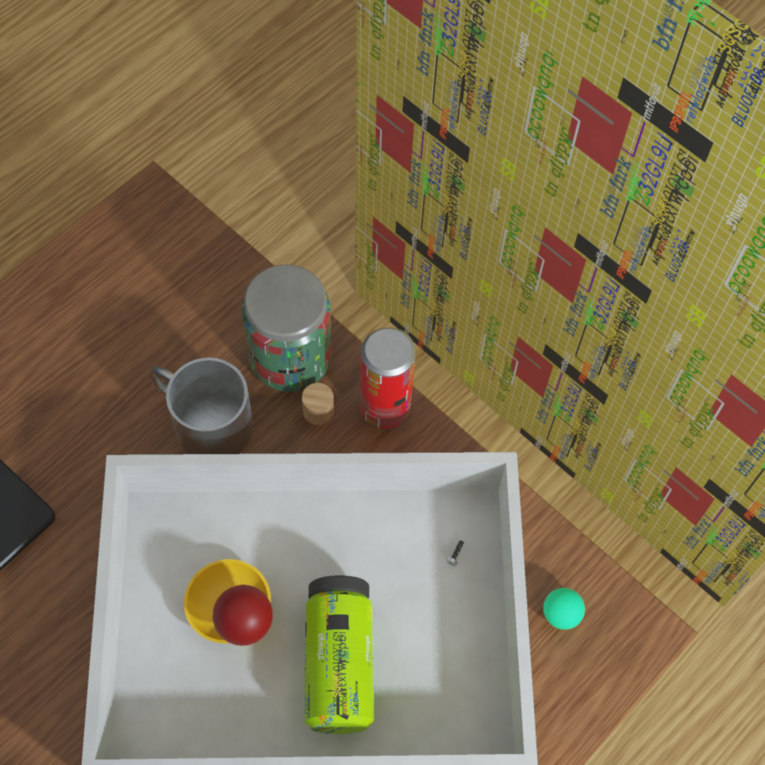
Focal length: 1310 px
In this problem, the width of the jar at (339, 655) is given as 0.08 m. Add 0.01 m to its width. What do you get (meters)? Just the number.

0.09

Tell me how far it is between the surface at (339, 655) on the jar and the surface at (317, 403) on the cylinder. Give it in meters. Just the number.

0.35

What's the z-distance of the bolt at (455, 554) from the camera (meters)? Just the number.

1.67

